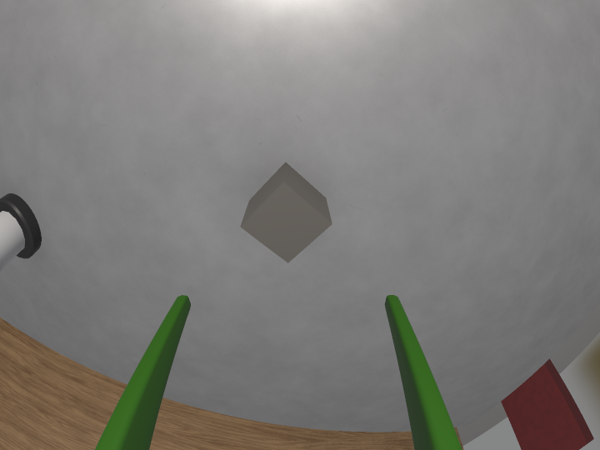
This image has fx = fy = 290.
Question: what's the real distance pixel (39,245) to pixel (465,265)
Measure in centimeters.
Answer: 53.6 cm

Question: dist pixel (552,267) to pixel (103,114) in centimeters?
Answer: 58.3 cm

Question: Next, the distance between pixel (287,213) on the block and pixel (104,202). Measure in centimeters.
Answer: 19.8 cm

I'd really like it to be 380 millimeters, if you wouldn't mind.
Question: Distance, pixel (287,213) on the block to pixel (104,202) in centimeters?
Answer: 19.8 cm

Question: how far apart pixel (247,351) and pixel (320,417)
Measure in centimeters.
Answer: 25.1 cm

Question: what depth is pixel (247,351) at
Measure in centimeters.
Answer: 36.2 cm

